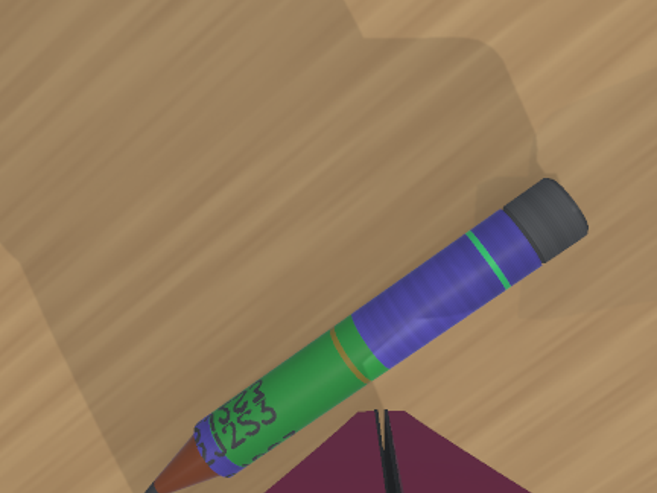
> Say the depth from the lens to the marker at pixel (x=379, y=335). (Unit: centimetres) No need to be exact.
14 centimetres
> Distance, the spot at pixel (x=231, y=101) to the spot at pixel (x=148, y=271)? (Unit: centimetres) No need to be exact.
5 centimetres
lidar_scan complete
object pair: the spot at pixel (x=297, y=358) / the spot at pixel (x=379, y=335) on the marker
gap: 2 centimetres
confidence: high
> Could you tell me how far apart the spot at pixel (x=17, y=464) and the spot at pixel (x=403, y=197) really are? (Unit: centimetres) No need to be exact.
12 centimetres
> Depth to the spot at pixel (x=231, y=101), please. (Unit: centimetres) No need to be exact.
14 centimetres
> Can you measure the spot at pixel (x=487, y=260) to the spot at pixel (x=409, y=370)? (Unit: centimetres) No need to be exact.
4 centimetres
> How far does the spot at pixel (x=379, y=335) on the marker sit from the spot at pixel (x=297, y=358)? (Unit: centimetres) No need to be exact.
2 centimetres
